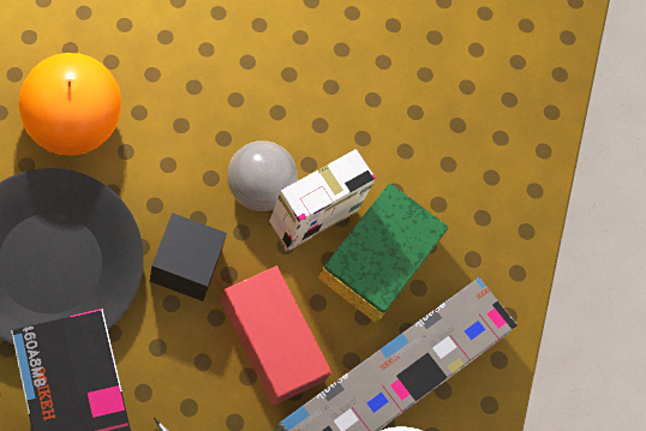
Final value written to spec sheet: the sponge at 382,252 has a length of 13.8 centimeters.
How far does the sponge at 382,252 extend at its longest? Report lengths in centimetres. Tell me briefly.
The overall length of the sponge at 382,252 works out to 13.8 centimeters.
